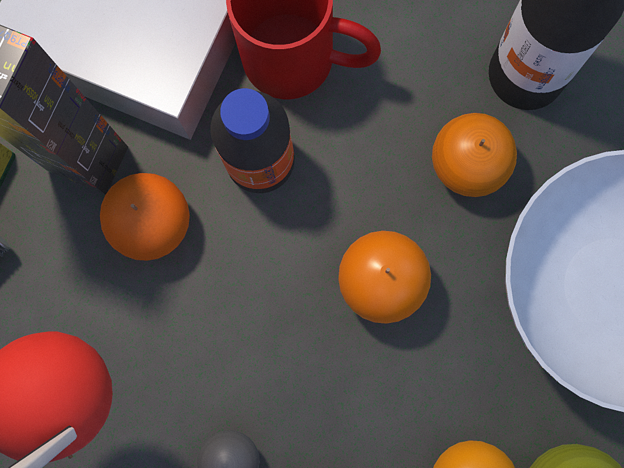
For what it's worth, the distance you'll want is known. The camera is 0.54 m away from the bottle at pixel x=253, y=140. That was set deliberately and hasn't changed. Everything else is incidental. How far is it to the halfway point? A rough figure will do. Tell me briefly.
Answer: It works out to 0.27 m.
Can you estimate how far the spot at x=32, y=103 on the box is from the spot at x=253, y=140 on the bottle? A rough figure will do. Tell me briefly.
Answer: I get 0.14 m.
